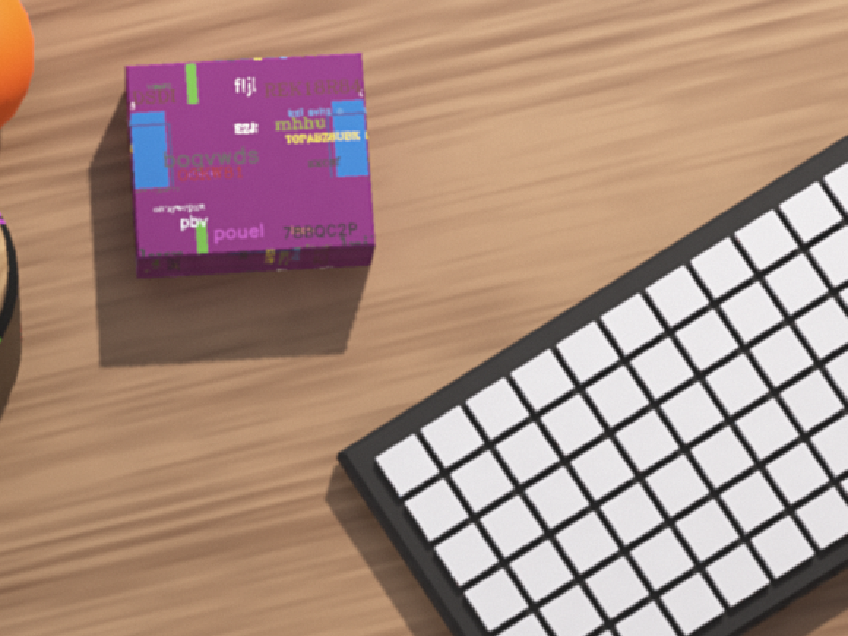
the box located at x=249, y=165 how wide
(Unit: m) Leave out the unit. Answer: 0.08
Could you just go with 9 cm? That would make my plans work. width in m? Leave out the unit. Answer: 0.08
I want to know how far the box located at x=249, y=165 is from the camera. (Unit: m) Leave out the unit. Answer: 1.76
